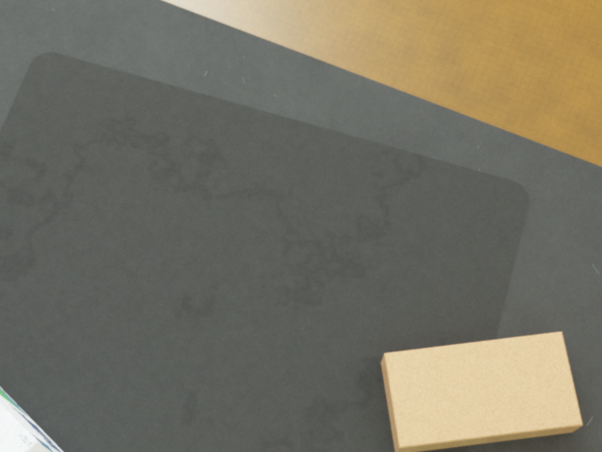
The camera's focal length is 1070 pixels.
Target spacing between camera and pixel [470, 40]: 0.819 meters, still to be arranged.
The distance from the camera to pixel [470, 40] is 1.575 meters.
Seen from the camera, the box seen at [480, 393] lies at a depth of 0.69 meters.
